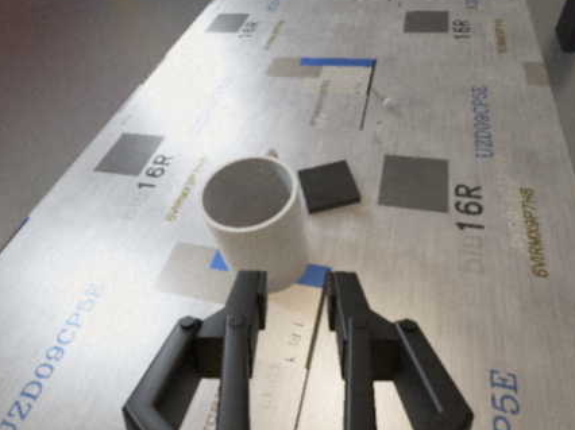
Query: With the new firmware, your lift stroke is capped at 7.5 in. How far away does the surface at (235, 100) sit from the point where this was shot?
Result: 19.8 in
